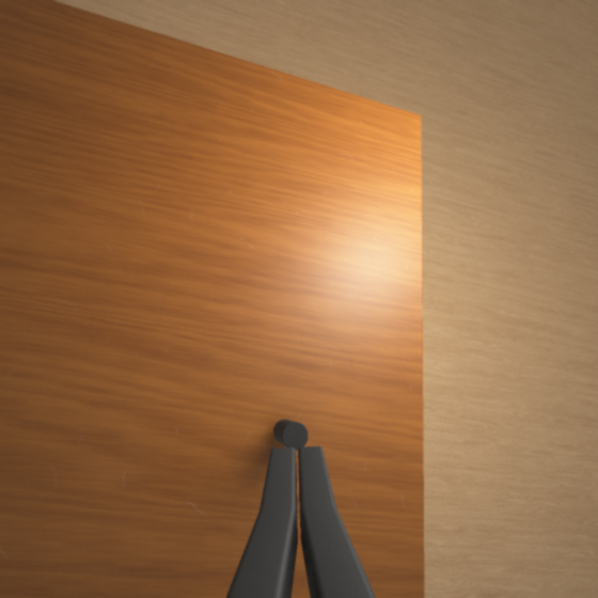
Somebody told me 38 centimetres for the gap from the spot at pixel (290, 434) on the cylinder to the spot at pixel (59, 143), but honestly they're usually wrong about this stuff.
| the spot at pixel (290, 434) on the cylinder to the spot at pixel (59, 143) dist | 44.7 centimetres. |
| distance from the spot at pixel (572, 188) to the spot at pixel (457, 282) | 96.8 centimetres. |
